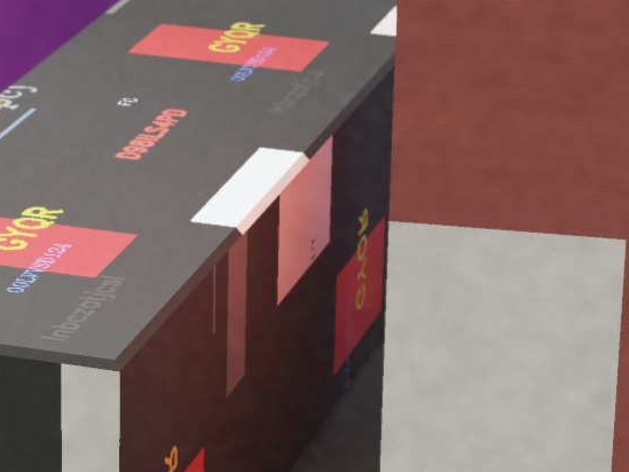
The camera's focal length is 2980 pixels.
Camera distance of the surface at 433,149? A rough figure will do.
Approximately 27 centimetres.
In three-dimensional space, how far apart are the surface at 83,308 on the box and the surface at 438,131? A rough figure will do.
Approximately 5 centimetres.
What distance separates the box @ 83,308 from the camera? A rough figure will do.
Approximately 30 centimetres.
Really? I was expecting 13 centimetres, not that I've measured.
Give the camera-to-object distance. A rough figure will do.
Approximately 30 centimetres.
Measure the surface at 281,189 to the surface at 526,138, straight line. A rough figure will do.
Approximately 7 centimetres.
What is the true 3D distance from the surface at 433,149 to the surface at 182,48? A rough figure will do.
Approximately 12 centimetres.
